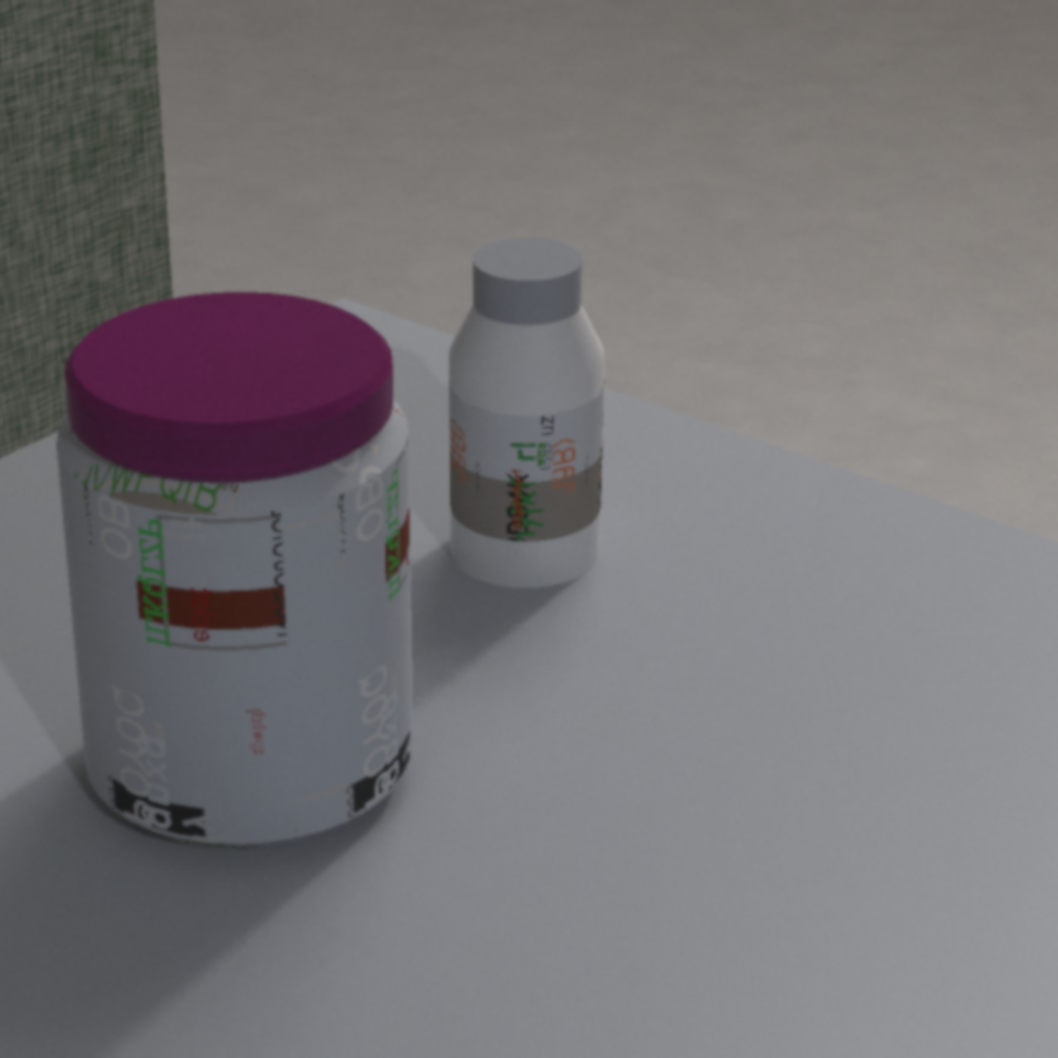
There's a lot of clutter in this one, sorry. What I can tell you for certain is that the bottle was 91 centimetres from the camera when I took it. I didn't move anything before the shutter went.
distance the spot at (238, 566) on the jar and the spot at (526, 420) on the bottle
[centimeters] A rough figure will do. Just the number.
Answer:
19
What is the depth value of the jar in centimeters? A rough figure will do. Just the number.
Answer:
74
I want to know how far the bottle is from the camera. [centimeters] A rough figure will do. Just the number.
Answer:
91
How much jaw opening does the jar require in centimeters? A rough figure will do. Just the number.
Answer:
10
